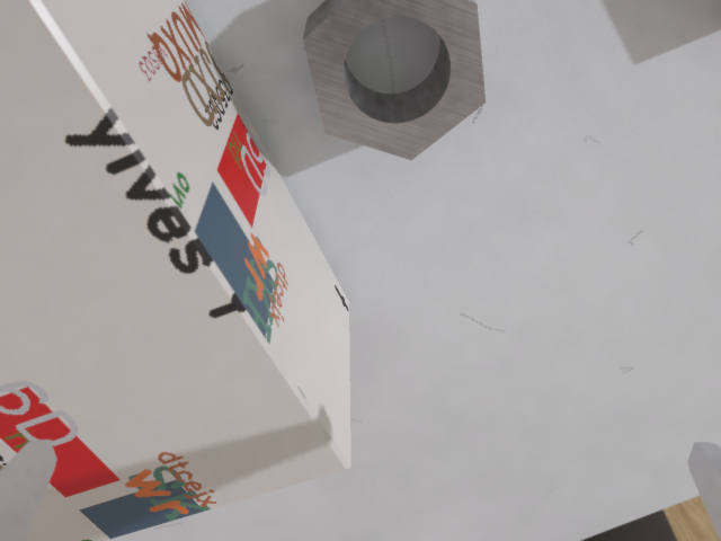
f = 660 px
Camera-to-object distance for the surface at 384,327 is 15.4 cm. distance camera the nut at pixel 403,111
11.5 cm

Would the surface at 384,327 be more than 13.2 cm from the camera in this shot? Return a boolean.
true

